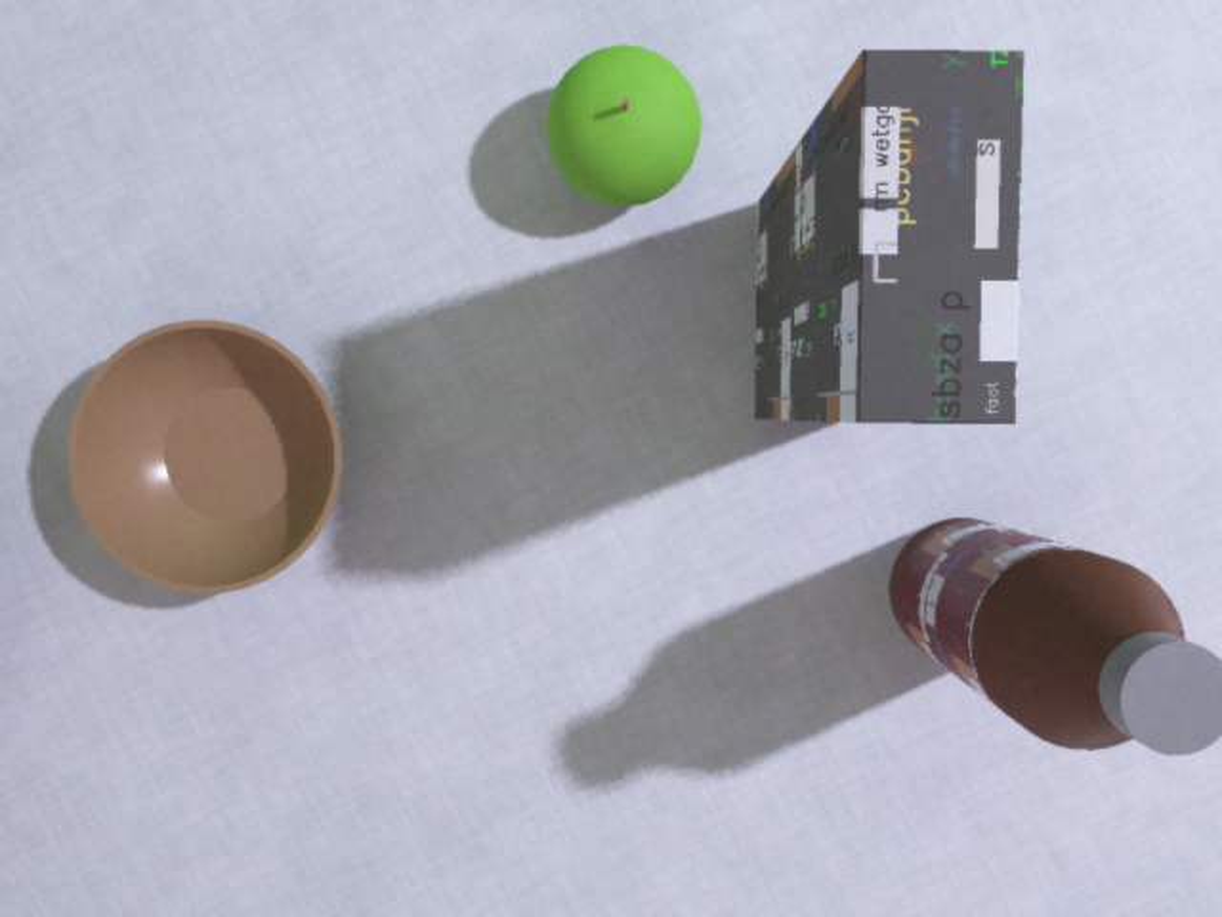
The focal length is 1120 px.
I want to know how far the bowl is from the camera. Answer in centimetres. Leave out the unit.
46.9
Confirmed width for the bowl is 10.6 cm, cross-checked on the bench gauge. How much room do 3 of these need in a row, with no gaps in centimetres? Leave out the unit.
31.8
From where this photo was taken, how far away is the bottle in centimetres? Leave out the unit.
32.5
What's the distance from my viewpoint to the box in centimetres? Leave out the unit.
27.2
